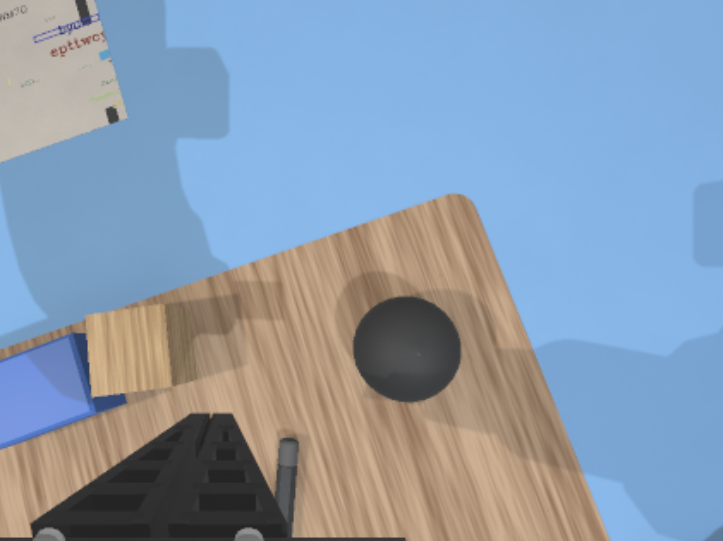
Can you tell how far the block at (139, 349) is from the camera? 16.4 cm
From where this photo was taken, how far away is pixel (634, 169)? 22.8 cm
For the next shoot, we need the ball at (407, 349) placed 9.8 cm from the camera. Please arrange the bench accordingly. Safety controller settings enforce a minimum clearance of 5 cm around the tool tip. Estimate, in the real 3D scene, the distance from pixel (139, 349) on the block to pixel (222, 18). 17.4 cm
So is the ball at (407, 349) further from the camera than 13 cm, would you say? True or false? true
